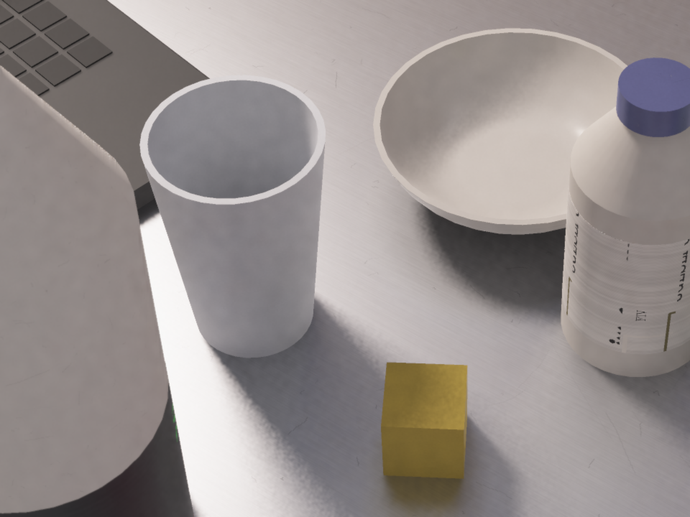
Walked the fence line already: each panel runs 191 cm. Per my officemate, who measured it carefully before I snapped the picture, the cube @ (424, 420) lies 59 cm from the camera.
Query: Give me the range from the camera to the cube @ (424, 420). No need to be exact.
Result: The stated value is 59 cm.
